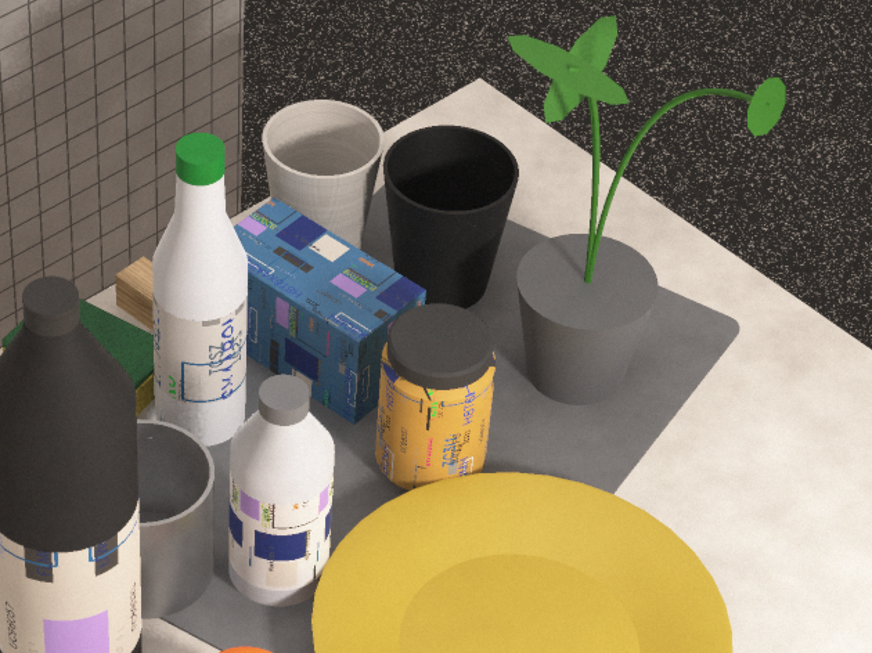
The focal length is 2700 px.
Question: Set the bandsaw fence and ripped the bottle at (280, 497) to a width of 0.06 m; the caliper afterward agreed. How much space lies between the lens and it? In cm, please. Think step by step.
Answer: True size = 6.0 cm (given)
Edges: (231, 489), (332, 491)
Size in pixels = √((332 − 231)² + (491 − 489)²) = 101 px
Depth = focal length × true size / size in pixels = 2700 × 6.0 / 101 = 160.4 cm
